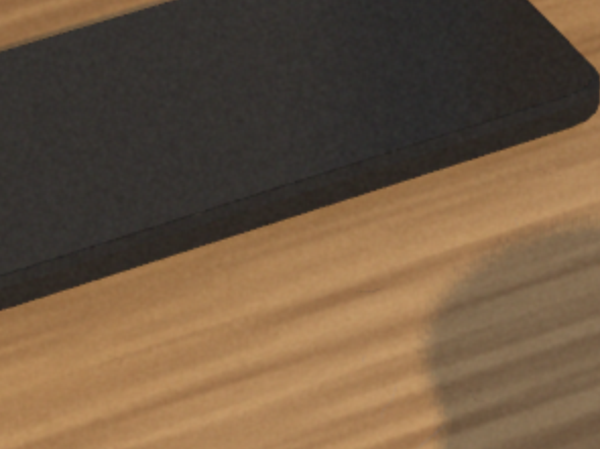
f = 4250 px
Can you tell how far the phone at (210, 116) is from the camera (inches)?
32.8 inches
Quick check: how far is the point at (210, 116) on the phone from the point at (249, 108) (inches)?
0.3 inches
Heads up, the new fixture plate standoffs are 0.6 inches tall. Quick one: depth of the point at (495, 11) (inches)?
33.9 inches
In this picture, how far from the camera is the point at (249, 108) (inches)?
32.9 inches
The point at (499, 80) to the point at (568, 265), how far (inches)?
2 inches
